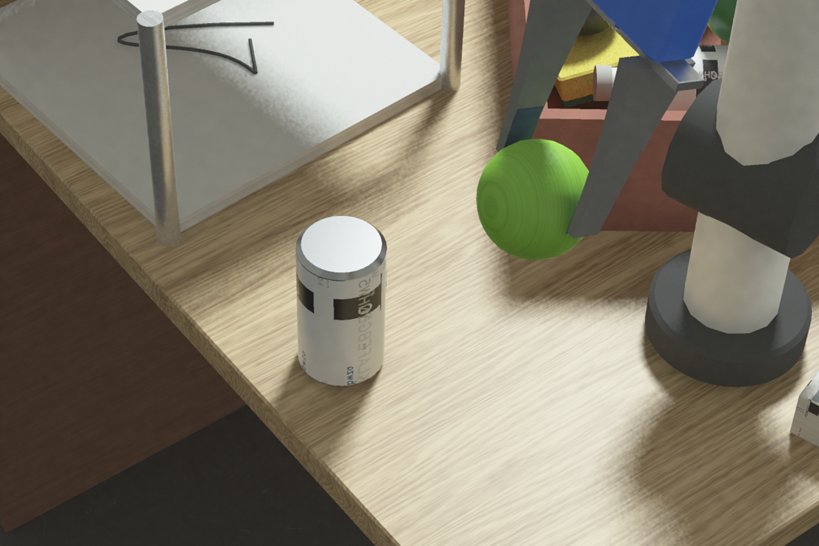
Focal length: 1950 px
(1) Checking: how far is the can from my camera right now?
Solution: 1.4m
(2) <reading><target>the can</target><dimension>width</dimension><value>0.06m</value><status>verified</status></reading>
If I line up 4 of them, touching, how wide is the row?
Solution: 0.24m
